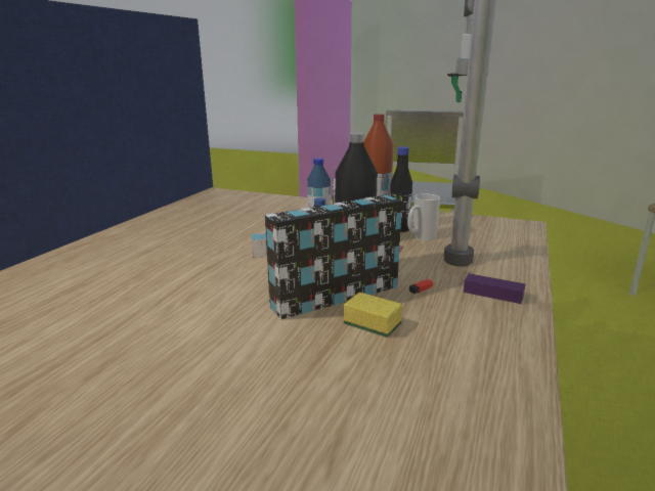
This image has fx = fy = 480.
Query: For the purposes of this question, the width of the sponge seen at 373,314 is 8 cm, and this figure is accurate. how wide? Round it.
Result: 8 cm wide.
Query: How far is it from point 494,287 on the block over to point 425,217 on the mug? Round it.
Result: I get 43 cm.
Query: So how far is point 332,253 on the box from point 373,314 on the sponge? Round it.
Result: It comes to 18 cm.
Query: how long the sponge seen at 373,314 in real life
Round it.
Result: 13 cm.
